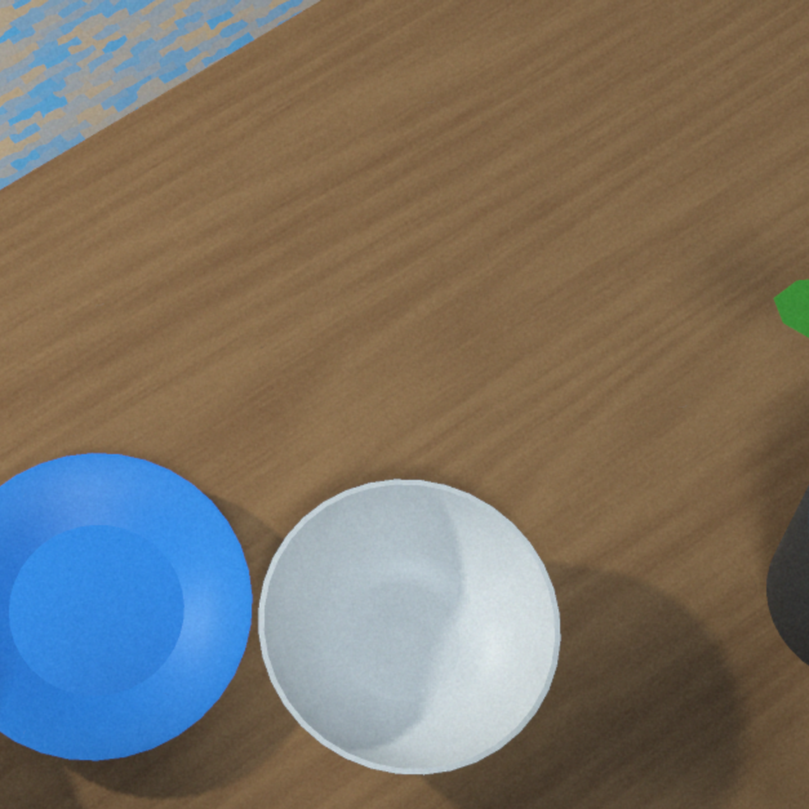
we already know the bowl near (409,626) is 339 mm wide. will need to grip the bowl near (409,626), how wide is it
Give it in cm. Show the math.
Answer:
True span = 33.9 cm (given)
No estimate is needed, so the answer is 33.9 cm.
